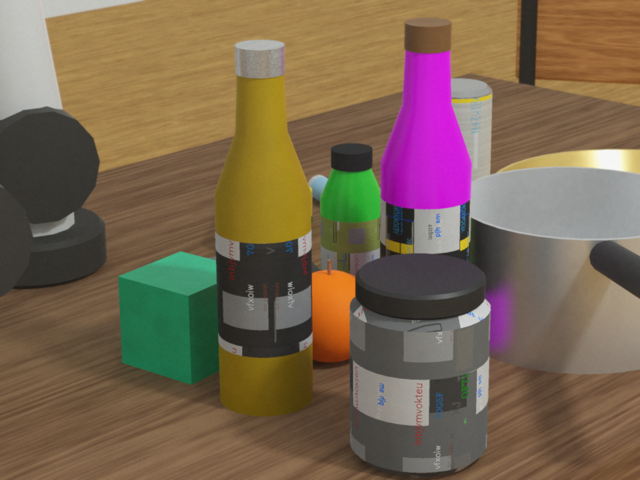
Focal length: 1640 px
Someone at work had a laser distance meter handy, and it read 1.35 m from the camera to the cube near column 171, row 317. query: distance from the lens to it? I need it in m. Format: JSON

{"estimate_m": 1.35}

